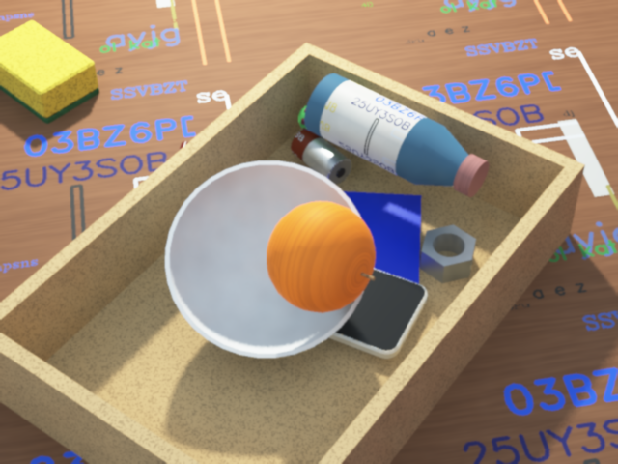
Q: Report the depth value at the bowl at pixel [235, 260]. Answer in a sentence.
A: I'd say 85 cm.
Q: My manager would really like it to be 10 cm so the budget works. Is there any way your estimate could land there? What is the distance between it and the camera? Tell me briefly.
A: Looks like 85 cm.
